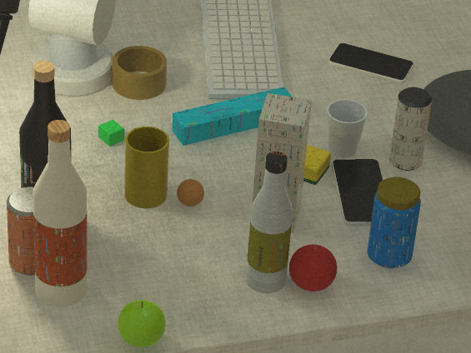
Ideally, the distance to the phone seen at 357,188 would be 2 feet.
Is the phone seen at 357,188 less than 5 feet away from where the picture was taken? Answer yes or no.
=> no
